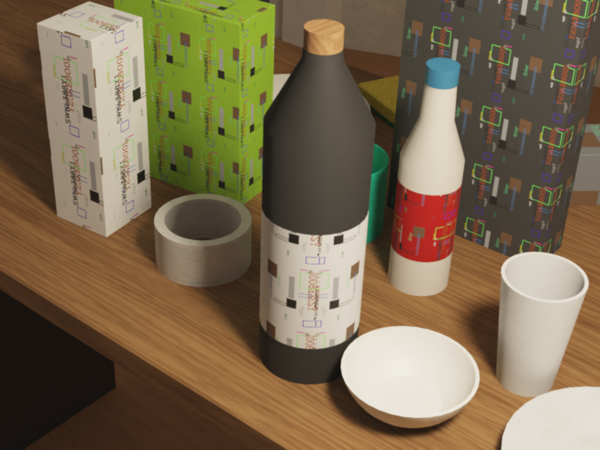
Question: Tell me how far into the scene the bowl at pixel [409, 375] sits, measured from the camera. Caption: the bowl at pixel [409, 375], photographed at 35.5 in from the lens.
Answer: 35.5 in

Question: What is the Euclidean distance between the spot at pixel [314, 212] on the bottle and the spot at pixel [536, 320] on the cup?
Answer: 7.9 in

